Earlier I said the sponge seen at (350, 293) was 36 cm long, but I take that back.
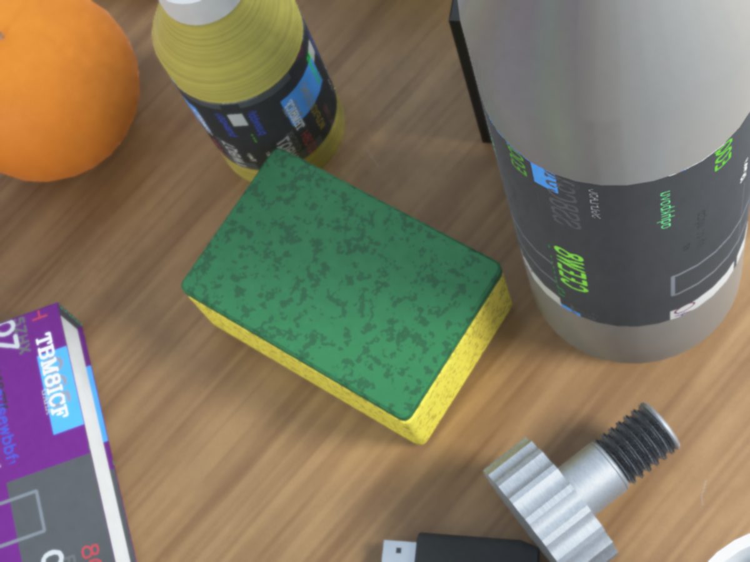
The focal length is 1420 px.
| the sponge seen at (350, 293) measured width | 7 cm |
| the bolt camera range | 45.5 cm |
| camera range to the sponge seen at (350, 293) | 48.9 cm |
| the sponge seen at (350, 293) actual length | 10.3 cm |
